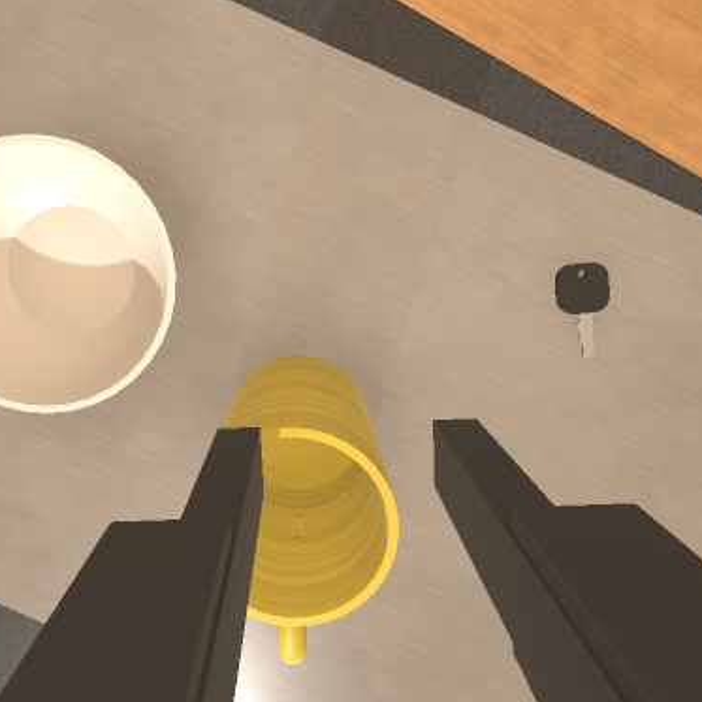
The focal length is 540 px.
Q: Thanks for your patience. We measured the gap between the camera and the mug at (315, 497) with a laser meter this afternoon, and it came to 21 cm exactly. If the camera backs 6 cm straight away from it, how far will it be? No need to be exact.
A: 27 cm.
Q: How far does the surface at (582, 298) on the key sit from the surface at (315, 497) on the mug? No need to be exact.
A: 12 cm.
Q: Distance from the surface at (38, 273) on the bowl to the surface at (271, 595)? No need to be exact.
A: 14 cm.
